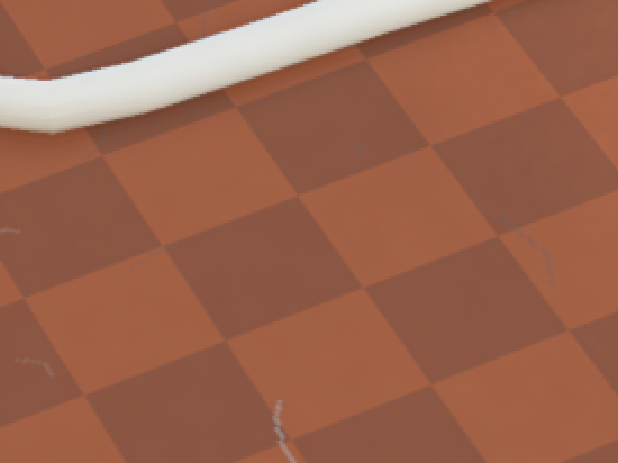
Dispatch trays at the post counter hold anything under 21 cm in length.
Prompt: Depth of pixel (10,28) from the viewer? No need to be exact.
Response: 51 cm, roughly.

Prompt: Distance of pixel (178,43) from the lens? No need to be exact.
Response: 51 cm or so.

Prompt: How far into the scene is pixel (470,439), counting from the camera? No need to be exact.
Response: Estimated at 46 cm.

